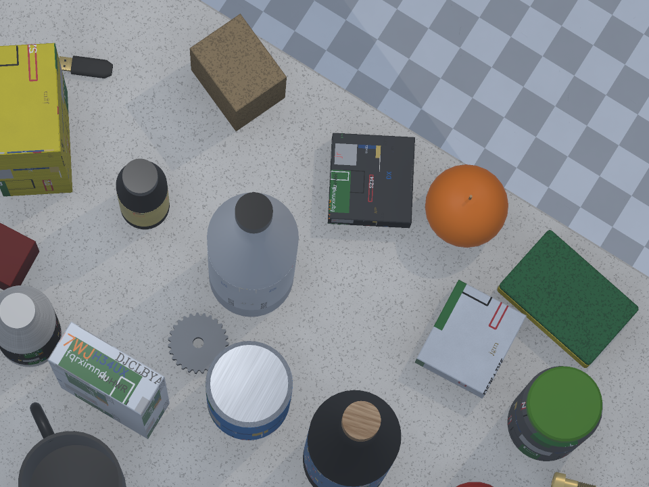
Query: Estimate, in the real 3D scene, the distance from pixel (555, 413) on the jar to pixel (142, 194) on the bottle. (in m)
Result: 0.4 m.
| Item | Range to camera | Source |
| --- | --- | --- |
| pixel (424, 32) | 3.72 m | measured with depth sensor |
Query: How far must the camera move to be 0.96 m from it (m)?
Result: 2.76 m.
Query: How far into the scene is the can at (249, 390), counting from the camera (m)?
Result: 2.48 m.
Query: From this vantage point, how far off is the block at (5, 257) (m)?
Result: 2.56 m.
